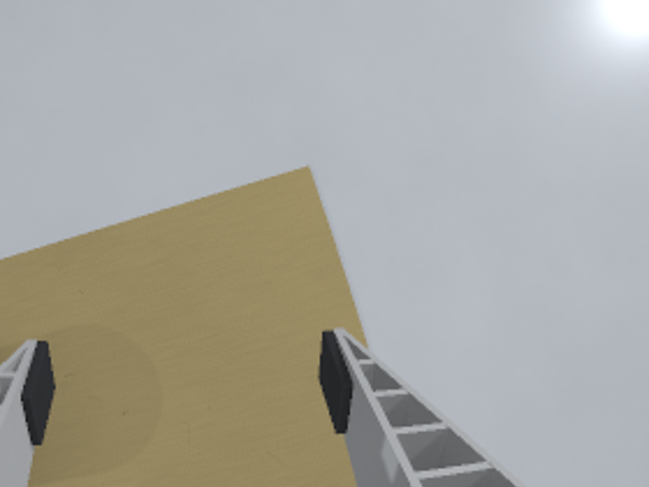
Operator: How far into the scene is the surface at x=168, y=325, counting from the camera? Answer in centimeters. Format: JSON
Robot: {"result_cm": 25.1}
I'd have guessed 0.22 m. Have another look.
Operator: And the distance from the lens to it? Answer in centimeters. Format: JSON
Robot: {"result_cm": 25.1}
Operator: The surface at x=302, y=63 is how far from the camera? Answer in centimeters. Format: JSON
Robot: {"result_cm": 27.7}
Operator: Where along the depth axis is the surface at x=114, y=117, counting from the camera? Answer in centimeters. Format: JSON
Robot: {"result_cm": 26.3}
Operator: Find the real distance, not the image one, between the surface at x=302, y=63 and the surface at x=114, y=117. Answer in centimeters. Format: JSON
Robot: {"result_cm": 8.6}
